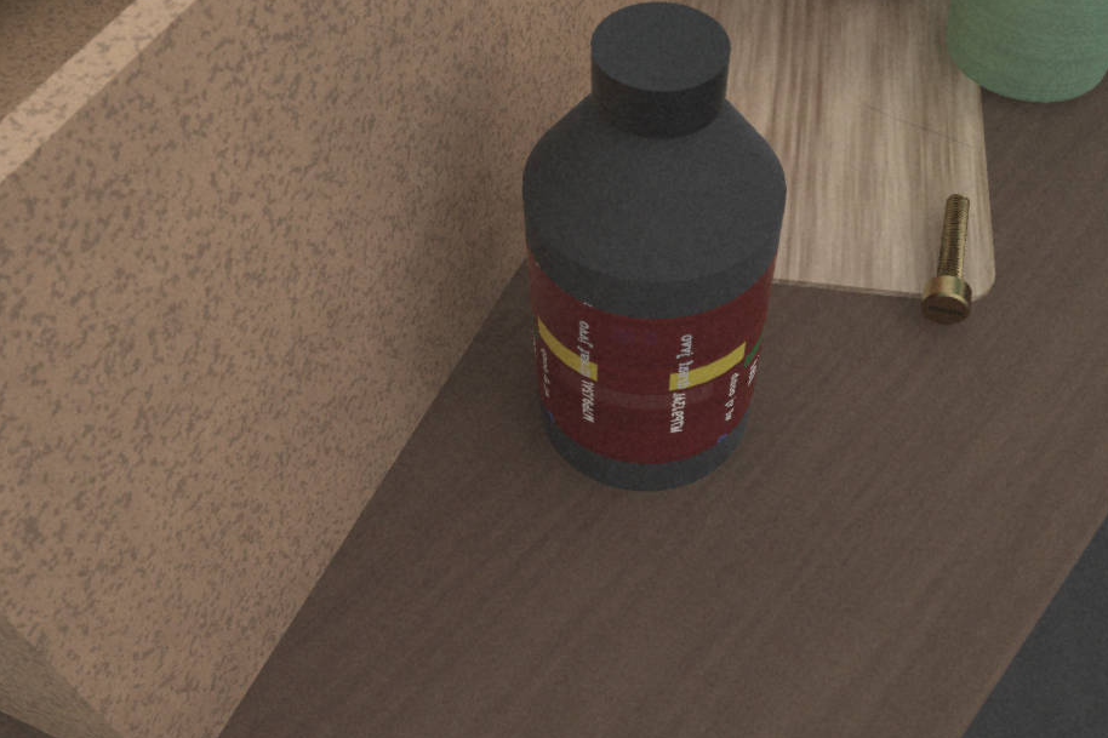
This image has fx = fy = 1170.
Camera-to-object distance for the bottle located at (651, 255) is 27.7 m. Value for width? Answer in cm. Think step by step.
27.7 m can't be right, so I'll go by the picture.
Depth ≈ 27.7 cm
Opposite edges: (526, 247), (777, 247)
Apparent size = 777 - 526 = 251 px
True size = depth · apparent size / focal length = 27.7 · 251 / 1170 = 5.9 cm
